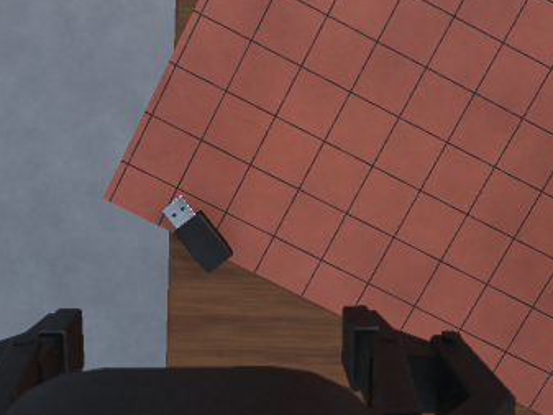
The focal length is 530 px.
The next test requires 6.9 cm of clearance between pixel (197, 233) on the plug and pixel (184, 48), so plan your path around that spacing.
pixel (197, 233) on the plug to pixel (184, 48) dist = 9 cm
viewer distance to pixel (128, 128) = 100.2 cm
